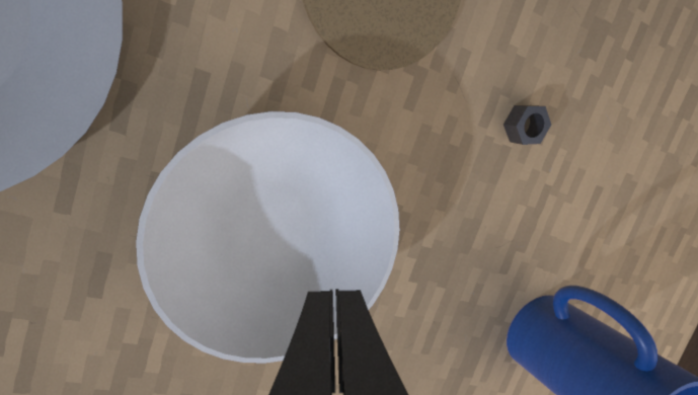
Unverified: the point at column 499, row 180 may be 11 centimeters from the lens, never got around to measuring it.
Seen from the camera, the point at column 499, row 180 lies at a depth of 32.4 centimeters.
